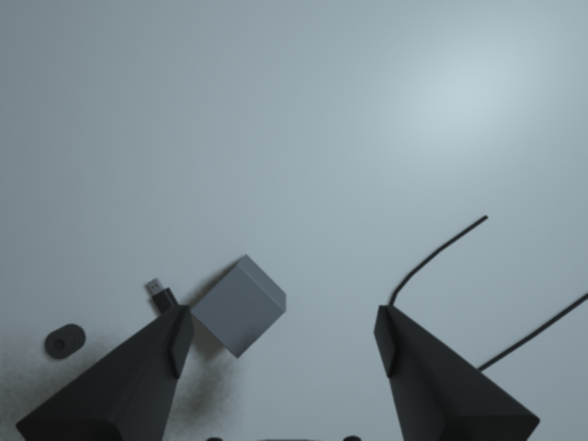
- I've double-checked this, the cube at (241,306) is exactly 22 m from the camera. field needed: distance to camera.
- That 22 m doesn't fit this picture. I'd estimate 22 cm.
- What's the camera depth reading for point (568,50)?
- 27.3 cm
